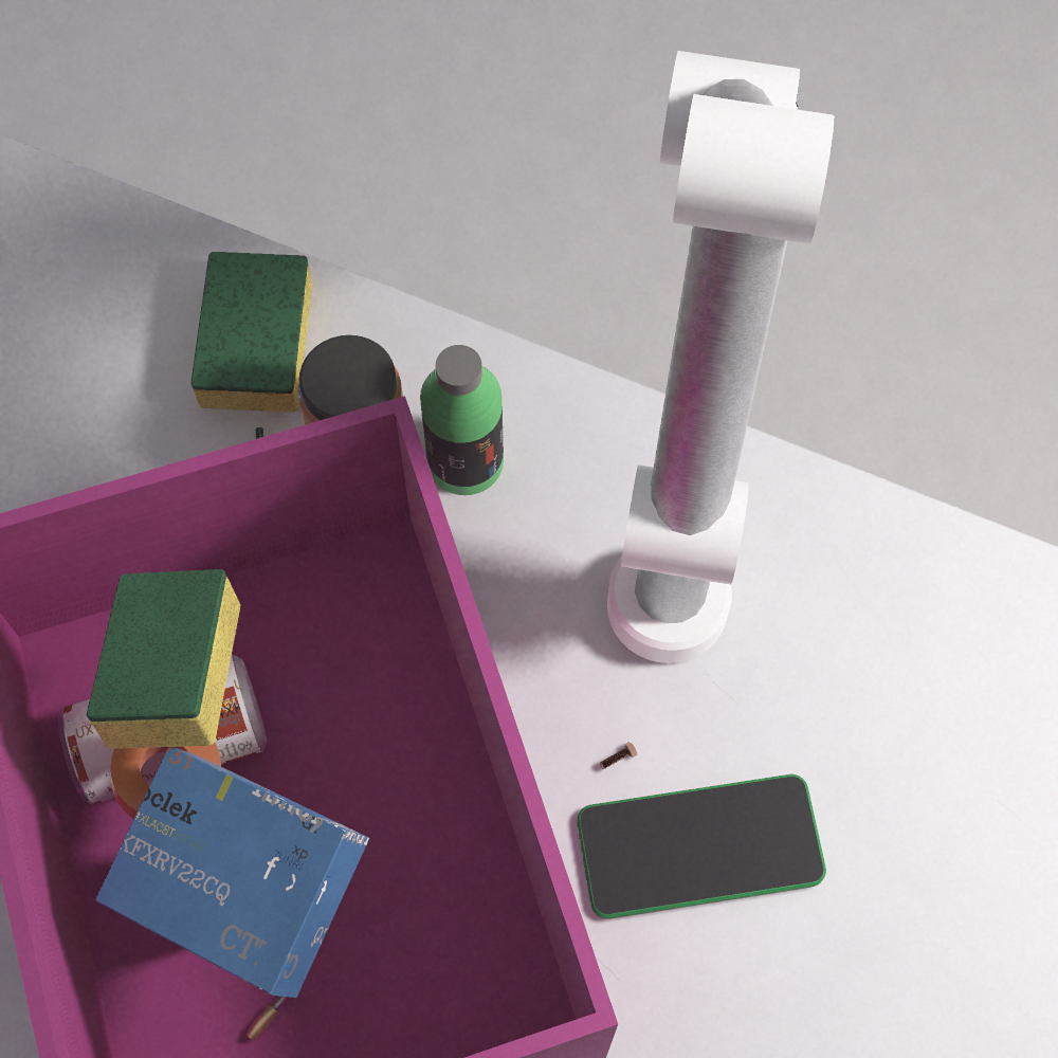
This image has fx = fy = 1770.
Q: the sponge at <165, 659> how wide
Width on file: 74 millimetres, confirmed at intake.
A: The answer is 74 millimetres.
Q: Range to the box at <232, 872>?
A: The camera is 1005 millimetres from the box at <232, 872>.
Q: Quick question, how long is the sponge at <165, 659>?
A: 108 millimetres.
